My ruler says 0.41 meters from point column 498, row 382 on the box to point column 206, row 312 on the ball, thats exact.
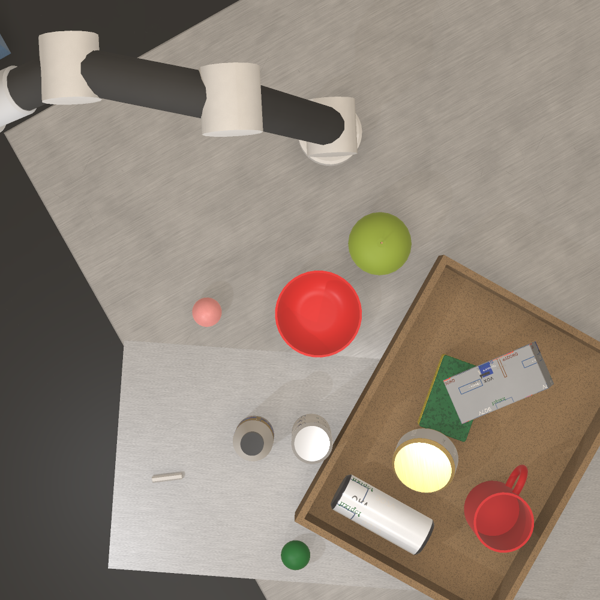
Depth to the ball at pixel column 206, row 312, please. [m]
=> 2.02 meters
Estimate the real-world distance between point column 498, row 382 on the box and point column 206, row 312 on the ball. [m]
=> 0.41 meters
